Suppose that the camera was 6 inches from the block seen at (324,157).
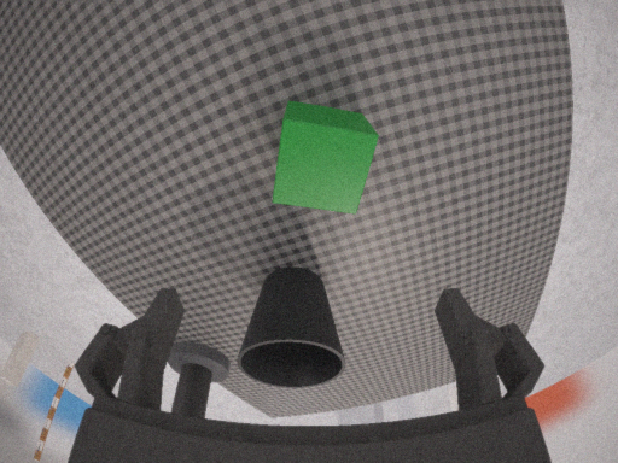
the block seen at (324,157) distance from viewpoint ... 6 inches
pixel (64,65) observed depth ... 6 inches
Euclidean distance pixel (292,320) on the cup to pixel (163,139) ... 7 inches
